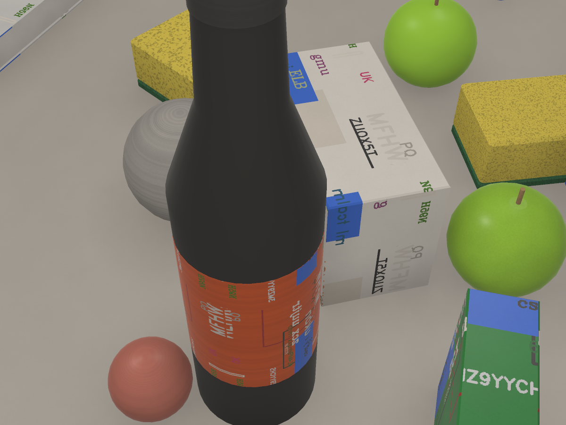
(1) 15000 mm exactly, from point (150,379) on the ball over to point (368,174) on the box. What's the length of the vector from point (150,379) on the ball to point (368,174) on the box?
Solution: Roughly 141 mm. The 15000 mm figure must have the wrong number or unit.
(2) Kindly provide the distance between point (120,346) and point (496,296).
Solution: Roughly 195 mm in a straight line.
